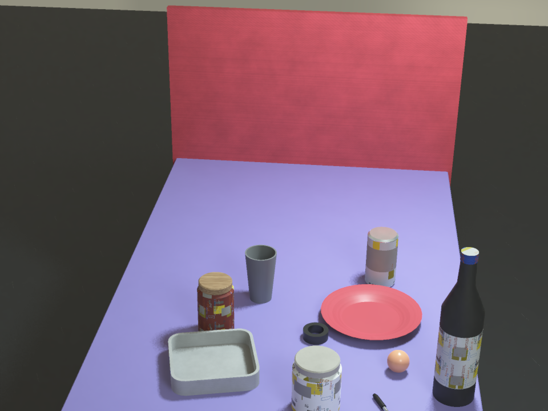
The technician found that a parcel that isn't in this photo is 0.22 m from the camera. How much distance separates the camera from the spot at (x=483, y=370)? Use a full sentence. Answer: The z-distance from the camera to the spot at (x=483, y=370) is 2.91 m.
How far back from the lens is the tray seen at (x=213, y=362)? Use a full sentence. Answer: The depth at the tray seen at (x=213, y=362) is 1.85 m.
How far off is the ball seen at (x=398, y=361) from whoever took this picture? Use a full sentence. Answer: Measured from the camera, the ball seen at (x=398, y=361) is 1.81 m away.
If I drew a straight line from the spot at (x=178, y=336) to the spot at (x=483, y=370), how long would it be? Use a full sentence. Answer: As the crow flies, the spot at (x=178, y=336) to the spot at (x=483, y=370) is 1.33 m.
